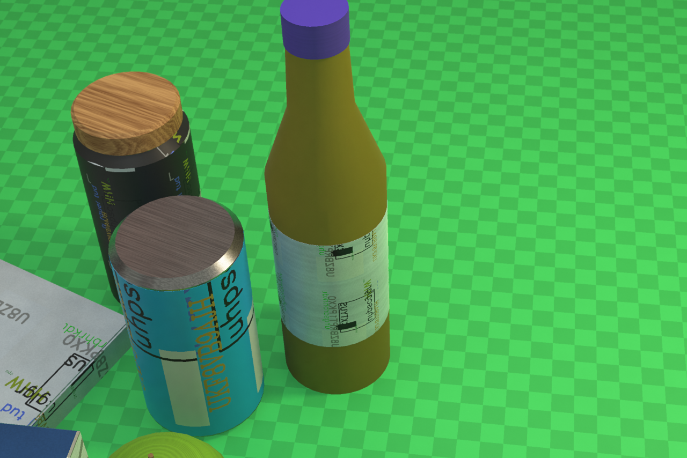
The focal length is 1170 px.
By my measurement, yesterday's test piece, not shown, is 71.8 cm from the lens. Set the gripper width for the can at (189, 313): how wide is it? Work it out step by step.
Distance ≈ 58.6 cm
Edges: (127, 331), (253, 300)
Size in pixels = sqrt((253 - 127)^2 + (331 - 300)^2) = 130 px
Real size = distance * size in pixels / focal length = 58.6 * 130 / 1170 = 6.5 cm
